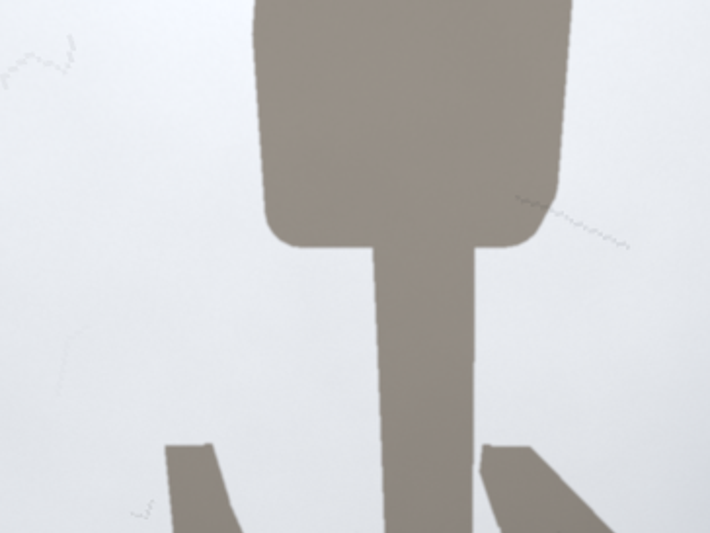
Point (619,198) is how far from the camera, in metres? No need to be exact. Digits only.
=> 0.12
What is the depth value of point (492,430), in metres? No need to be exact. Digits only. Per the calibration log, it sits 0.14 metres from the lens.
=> 0.14
